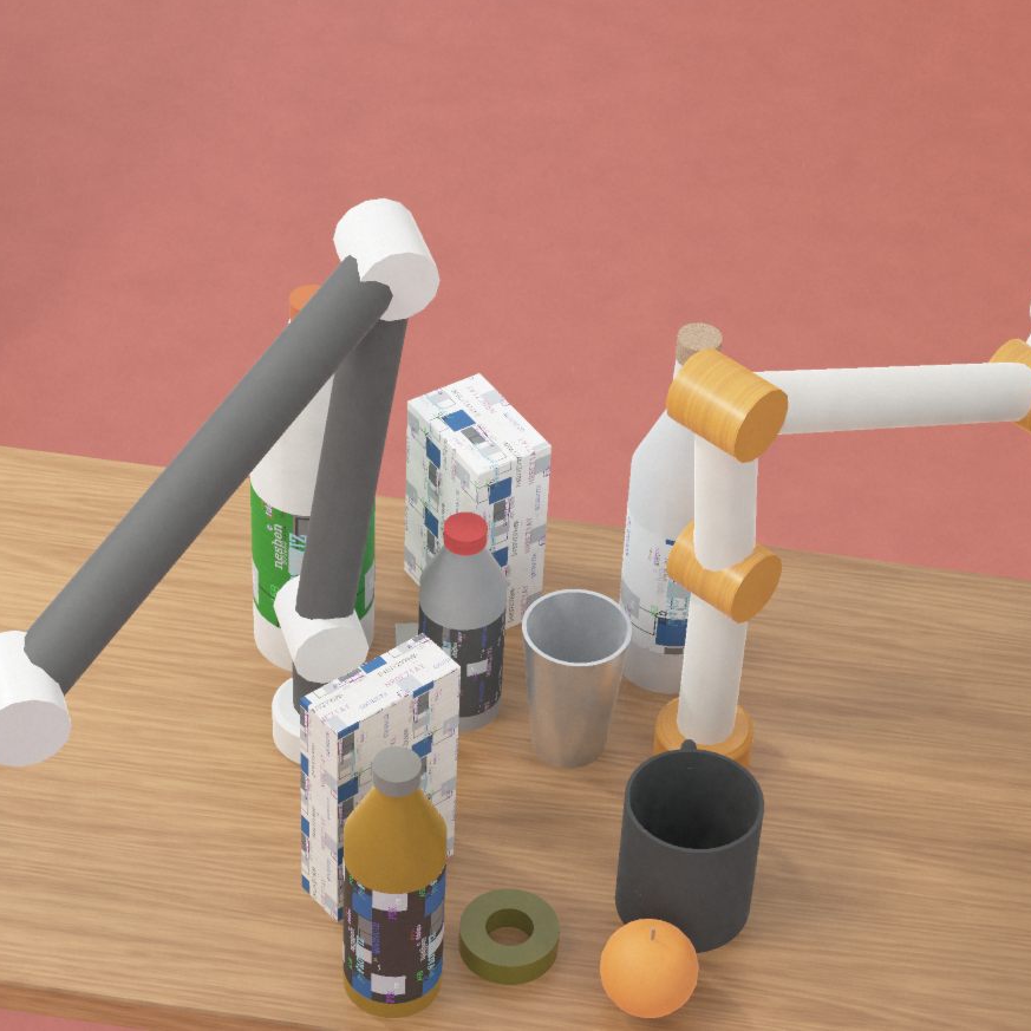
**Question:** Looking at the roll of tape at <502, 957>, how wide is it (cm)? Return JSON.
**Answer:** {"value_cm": 7}

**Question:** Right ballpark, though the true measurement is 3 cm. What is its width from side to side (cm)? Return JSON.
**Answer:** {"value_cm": 3}

